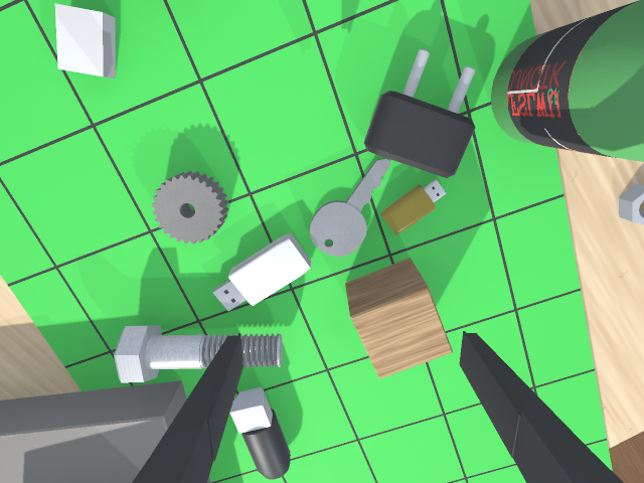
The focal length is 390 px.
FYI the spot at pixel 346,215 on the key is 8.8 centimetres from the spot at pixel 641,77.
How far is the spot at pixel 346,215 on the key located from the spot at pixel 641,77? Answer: 8.8 centimetres
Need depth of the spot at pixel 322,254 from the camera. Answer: 15 centimetres
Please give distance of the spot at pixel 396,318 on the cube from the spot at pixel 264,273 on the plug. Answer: 5 centimetres
